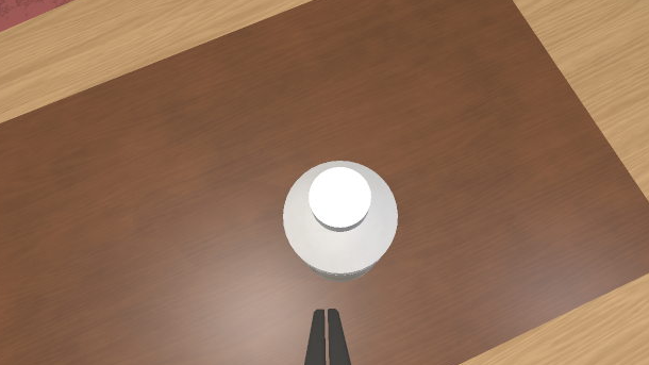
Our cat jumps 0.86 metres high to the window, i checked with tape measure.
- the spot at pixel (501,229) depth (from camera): 0.337 metres
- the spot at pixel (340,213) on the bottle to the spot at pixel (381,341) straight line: 0.162 metres
